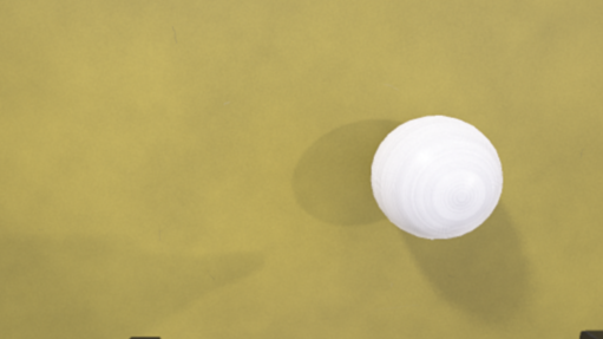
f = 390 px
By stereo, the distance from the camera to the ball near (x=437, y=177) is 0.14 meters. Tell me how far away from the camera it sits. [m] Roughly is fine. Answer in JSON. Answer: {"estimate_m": 0.14}
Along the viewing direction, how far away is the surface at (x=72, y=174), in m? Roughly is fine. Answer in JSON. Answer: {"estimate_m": 0.18}
